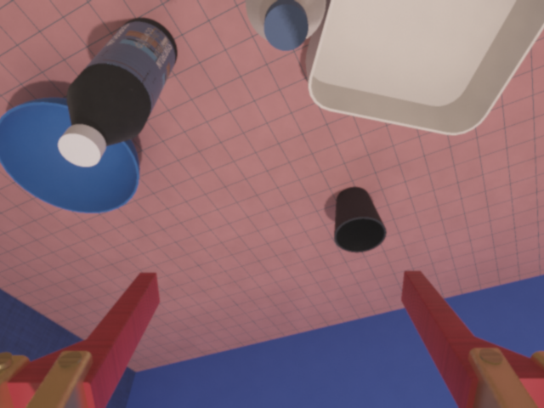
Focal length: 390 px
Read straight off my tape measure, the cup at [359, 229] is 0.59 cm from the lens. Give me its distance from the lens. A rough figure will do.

Roughly 0.59 m. The 0.59 cm figure must have the wrong number or unit.

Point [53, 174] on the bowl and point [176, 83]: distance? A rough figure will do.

0.22 m.

